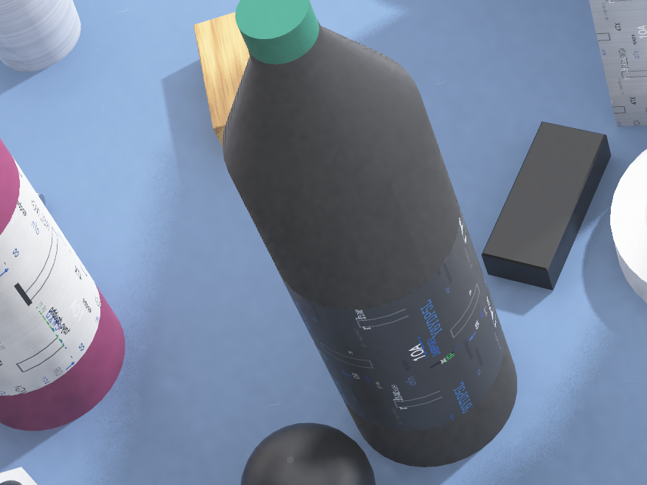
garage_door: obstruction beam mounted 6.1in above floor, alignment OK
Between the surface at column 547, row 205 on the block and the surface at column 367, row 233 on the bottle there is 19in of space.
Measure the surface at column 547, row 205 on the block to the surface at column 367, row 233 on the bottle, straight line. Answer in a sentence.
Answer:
The 3D distance between the surface at column 547, row 205 on the block and the surface at column 367, row 233 on the bottle comes to 19in.
